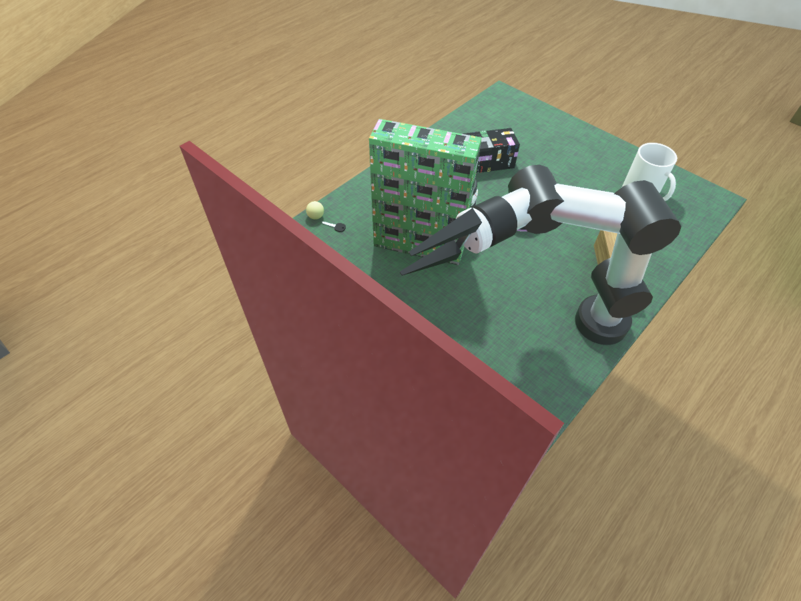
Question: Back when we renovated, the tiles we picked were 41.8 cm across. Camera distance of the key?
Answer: 119.7 cm

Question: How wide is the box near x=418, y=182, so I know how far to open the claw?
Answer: 19.4 cm

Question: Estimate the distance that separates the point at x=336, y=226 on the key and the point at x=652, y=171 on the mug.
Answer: 70.6 cm

